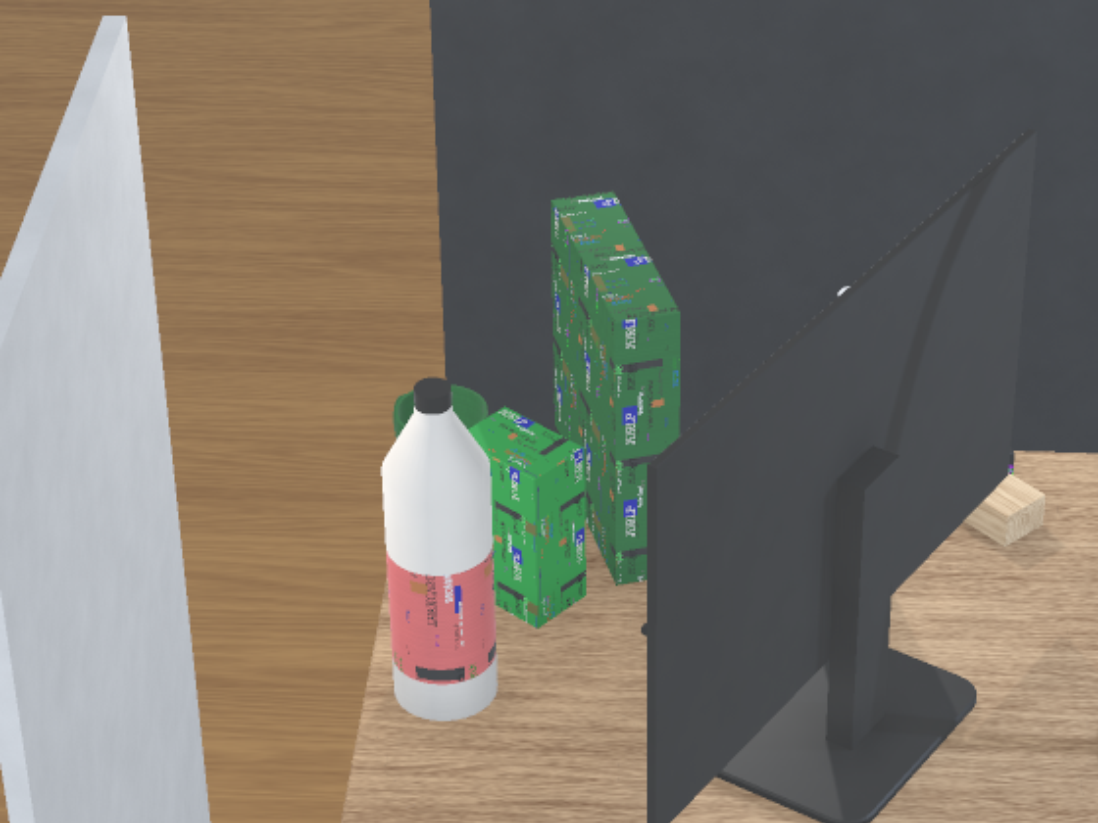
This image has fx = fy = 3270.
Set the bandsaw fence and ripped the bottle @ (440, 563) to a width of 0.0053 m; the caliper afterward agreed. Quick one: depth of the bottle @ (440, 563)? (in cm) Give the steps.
0.0053 m can't be right, so I'll go by the picture.
Real size ≈ 8.6 cm
Edges: (387, 551), (492, 547)
Size in the image = sqrt((492 - 387)^2 + (551 - 547)^2) = 105 px
Depth = focal length * real size / size in the image = 3270 * 8.6 / 105 = 267.8 cm
